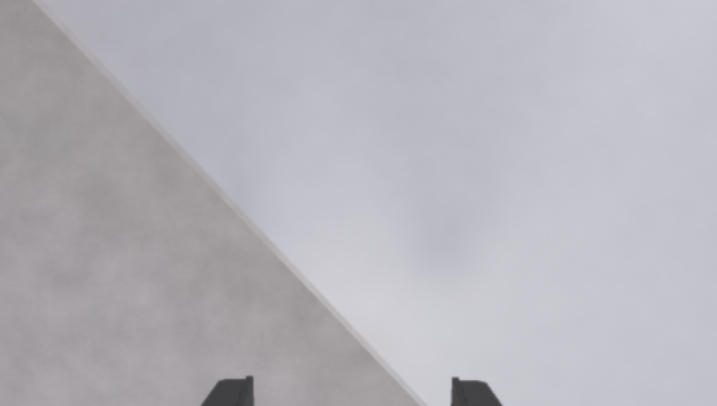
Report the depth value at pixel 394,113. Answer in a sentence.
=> Pixel 394,113 is at a depth of 10.8 centimetres.
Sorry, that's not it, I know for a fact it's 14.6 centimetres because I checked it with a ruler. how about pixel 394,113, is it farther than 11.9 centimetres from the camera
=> yes
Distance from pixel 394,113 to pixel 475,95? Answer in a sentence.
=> The Euclidean distance from pixel 475,95 to pixel 394,113 measures 2.1 centimetres.
